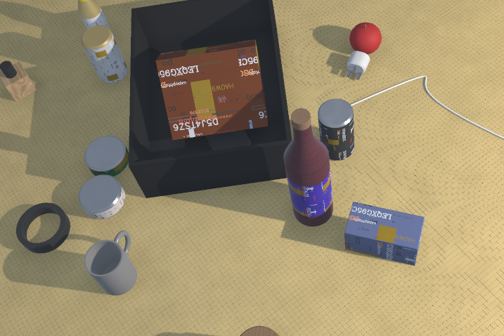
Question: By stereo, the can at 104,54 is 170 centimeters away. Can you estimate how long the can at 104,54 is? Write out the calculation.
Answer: Depth = 170.0 cm (your figure)
Edge pixels: (91, 27), (118, 81)
Size in pixels = √((118 − 91)² + (81 − 27)²) = 60 px
Focal length ≈ 690 px
Real size = depth × size in pixels / focal length = 170.0 × 60 / 690 = 14.8 cm
